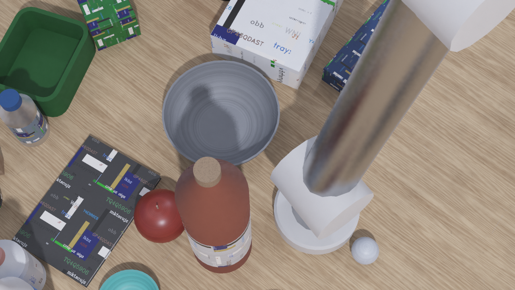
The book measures 5.3 in across.
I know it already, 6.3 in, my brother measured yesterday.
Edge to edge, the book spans 6.3 in.
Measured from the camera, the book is 50 in away.
